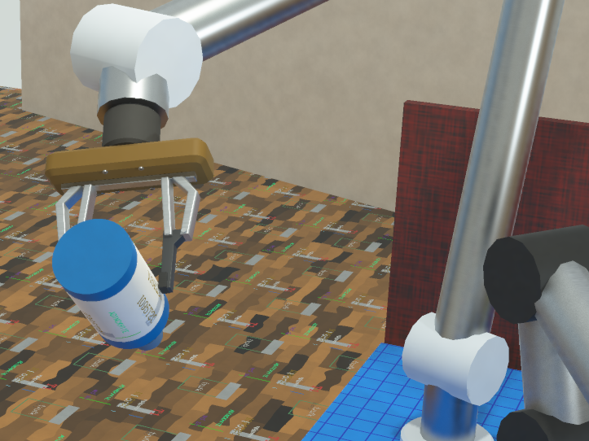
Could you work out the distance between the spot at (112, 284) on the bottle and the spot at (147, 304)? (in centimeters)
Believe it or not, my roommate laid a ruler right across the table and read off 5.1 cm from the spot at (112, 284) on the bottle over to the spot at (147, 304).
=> According to the information above, 5.1 cm.
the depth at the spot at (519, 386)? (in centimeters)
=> 141.6 cm.
